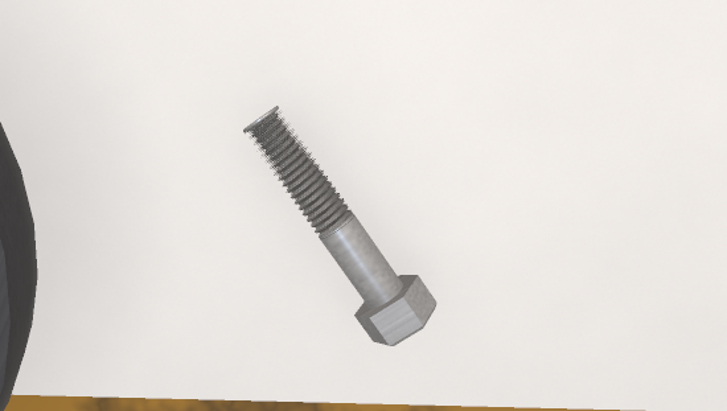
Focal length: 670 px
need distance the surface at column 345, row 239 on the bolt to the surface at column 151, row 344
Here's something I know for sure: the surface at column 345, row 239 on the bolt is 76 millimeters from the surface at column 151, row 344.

76 millimeters

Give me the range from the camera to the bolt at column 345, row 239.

184 millimeters

